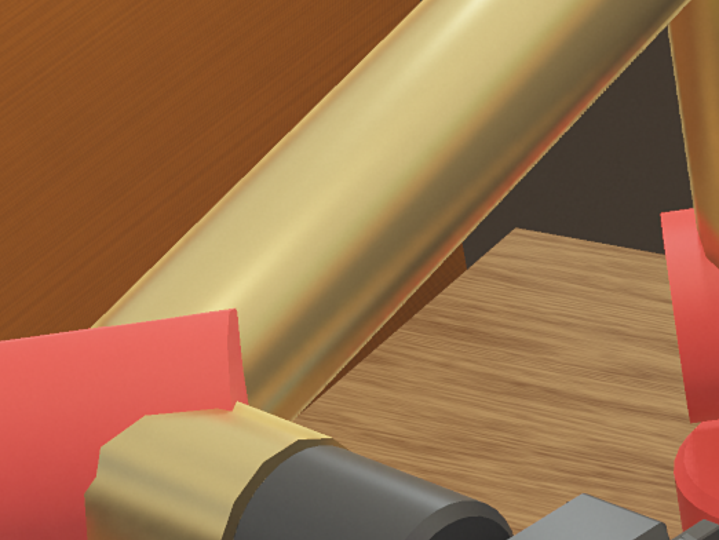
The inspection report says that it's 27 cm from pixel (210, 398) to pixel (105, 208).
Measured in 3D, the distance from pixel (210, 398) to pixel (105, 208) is 27 cm.
